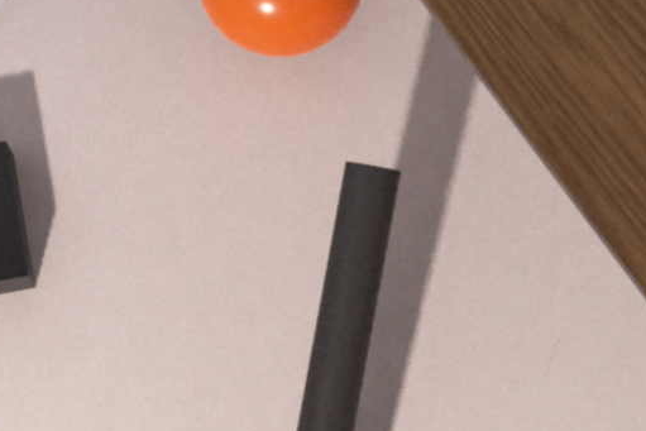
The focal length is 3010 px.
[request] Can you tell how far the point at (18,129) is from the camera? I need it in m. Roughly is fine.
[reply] Approx. 1.2 m.
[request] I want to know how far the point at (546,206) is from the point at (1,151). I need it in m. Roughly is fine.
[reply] Approx. 0.2 m.
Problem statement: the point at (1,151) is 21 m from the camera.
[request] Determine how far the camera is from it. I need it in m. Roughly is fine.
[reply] I think there's been a mix-up: it looks like 1.2 m, not 21 m.
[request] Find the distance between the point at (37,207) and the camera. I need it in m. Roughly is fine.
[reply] Approx. 1.2 m.
